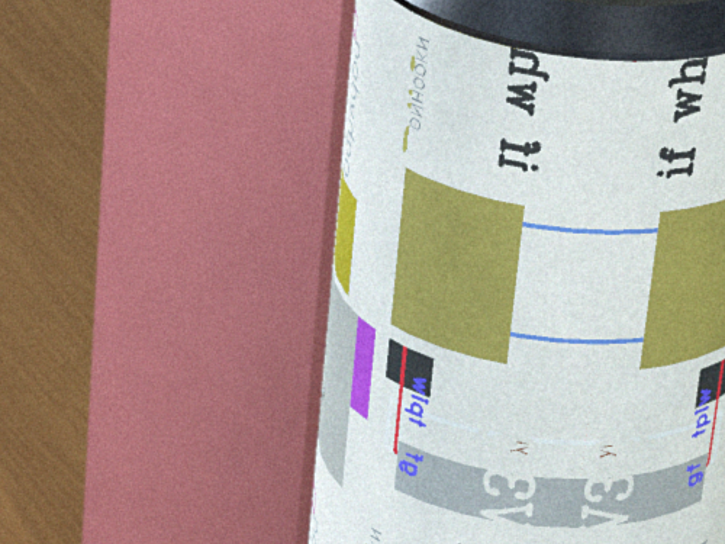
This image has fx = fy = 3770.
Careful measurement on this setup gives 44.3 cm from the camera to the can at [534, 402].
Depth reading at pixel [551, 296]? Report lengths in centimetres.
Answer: 43.7
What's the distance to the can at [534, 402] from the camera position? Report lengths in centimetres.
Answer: 44.3
